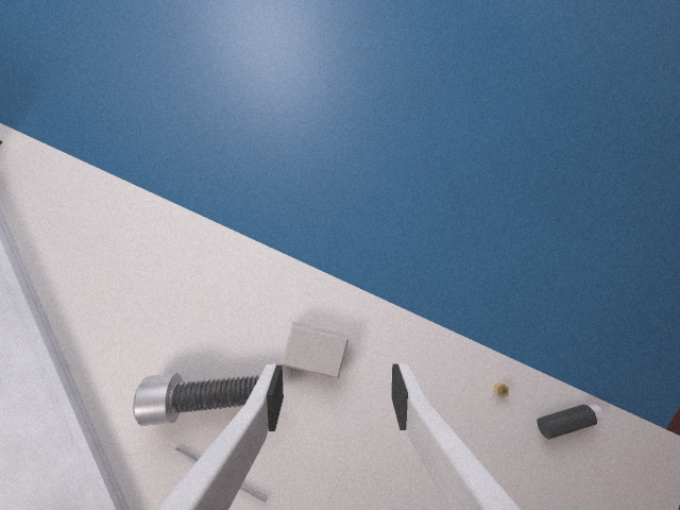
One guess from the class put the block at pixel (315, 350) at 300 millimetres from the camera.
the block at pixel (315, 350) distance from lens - 227 millimetres
